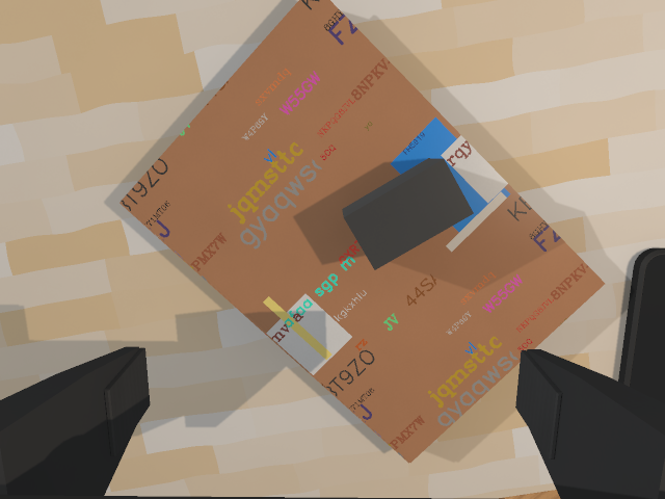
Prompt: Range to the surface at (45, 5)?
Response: 9 inches.

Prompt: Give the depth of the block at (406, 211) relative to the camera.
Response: 7.7 inches.

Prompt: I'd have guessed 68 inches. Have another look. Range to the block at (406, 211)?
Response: 7.7 inches.

